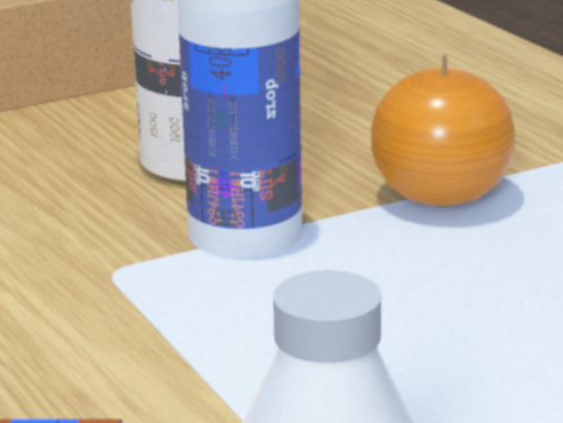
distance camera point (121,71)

1015 mm

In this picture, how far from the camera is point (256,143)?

790 mm

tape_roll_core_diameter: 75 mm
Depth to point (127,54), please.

1013 mm

